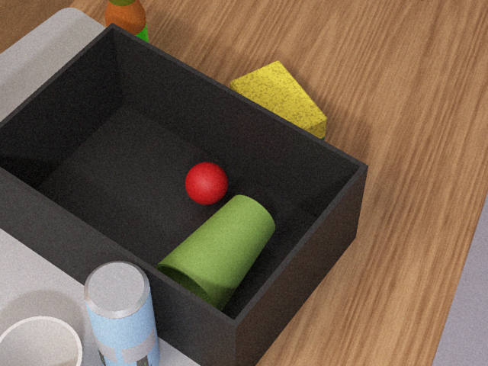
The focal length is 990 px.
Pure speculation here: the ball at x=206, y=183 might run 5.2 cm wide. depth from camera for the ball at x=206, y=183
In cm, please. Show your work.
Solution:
Physical span ≈ 4.1 cm
Edges: (185, 183), (227, 183)
Span in the image = 227 - 185 = 42 px
Depth = focal length × physical span / span in the image = 990 × 4.1 / 42 = 96.6 cm
